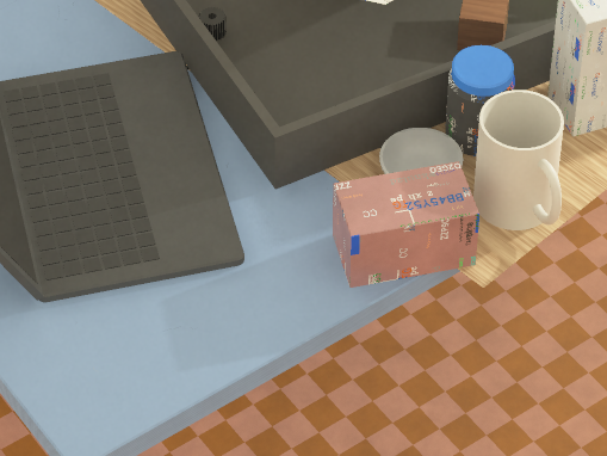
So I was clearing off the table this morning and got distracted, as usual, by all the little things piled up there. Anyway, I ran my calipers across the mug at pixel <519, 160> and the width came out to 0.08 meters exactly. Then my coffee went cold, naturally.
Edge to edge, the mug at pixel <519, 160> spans 0.08 meters.
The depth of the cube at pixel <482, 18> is 2.48 meters.
